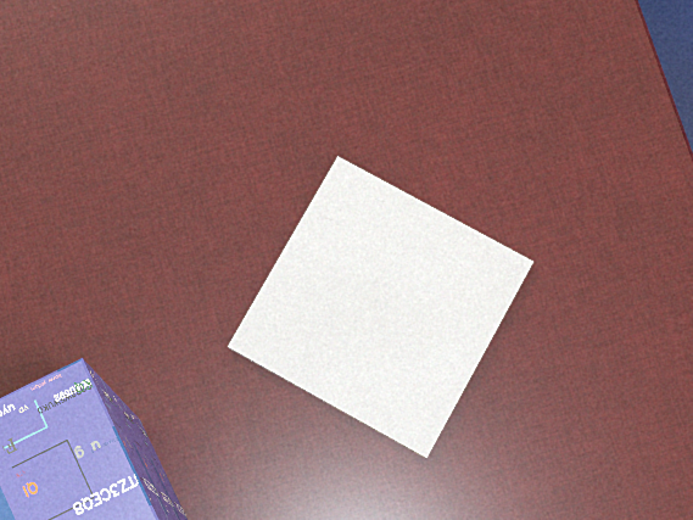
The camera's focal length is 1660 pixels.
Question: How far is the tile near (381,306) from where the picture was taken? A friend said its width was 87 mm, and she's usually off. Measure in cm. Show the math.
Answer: Real span ≈ 9.3 cm
Opposite edges: (283, 251), (479, 360)
Span in pixels = √((479 − 283)² + (360 − 251)²) = 224 px
Depth = focal length × real span / span in pixels = 1660 × 9.3 / 224 = 68.9 cm
